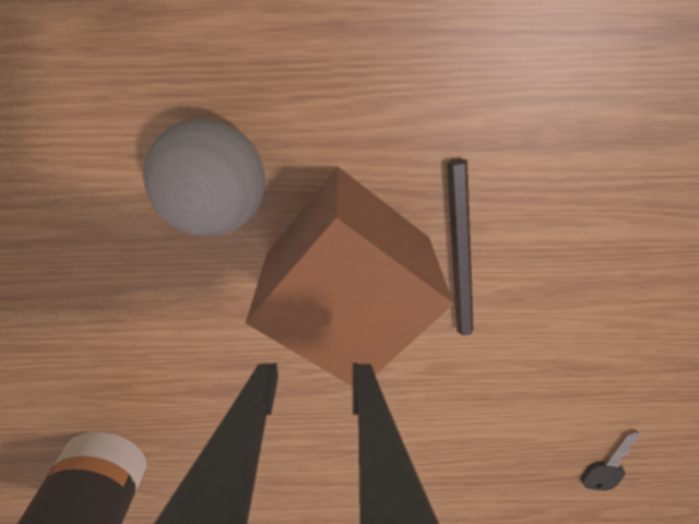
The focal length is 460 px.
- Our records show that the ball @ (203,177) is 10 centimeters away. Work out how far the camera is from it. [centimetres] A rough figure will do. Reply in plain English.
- That's given as 10 centimeters.
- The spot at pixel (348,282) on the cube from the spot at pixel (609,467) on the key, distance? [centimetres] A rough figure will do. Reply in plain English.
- I get 16 centimeters.
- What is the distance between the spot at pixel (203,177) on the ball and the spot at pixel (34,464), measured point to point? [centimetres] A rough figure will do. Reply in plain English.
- I get 16 centimeters.
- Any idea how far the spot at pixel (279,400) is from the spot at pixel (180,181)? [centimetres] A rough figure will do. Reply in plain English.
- Straight line: 10 centimeters.
